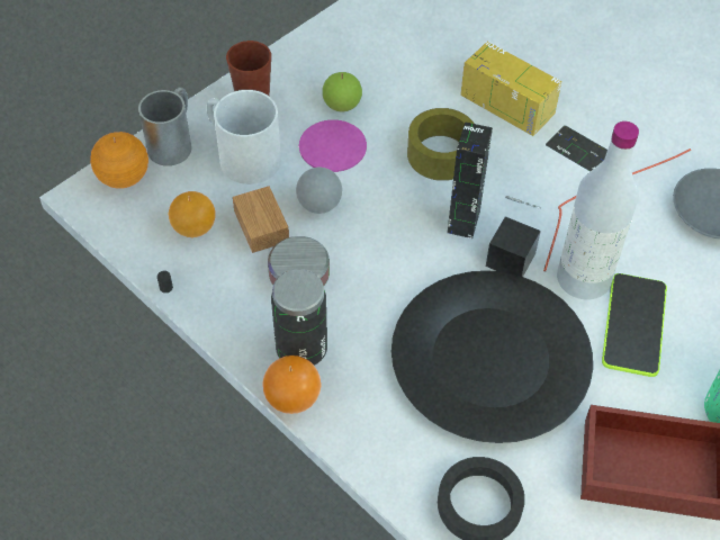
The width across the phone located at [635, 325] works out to 0.08 m.
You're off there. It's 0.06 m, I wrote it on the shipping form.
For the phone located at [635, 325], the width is 0.06 m.
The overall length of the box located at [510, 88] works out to 0.13 m.
